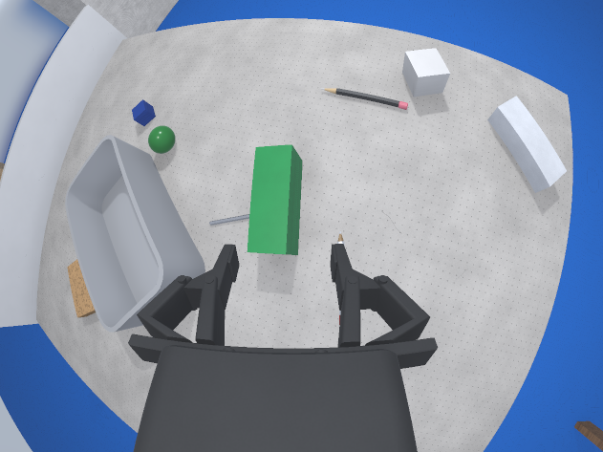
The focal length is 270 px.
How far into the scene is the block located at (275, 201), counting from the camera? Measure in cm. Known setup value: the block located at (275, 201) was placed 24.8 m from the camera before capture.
About 24.8 cm, going by the photo. Is 24.8 m a typo?

